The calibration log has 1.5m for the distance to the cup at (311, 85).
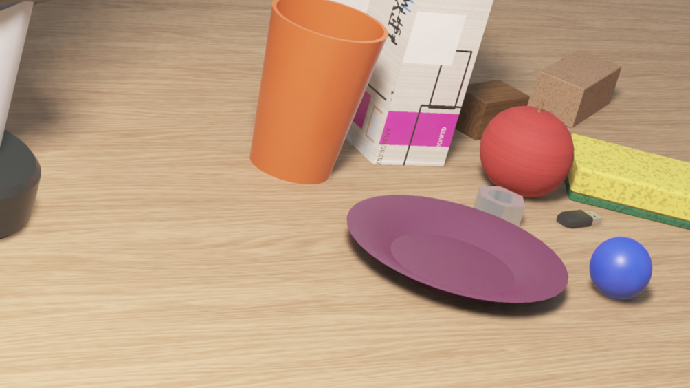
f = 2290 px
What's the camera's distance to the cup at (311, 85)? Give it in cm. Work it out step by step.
Depth = 150.0 cm (given)
No estimate is needed, so the answer is 150.0 cm.
